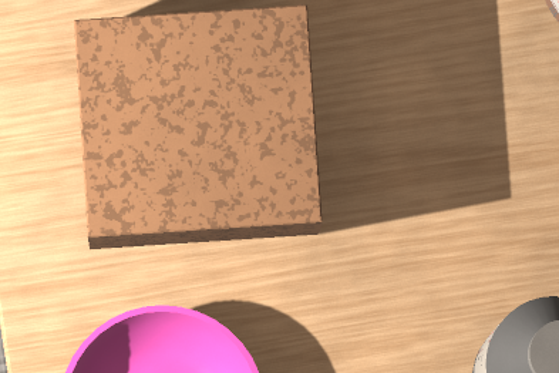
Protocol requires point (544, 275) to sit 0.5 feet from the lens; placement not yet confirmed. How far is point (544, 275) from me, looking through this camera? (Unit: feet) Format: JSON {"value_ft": 8}
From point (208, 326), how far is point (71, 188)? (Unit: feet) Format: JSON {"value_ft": 0.3}
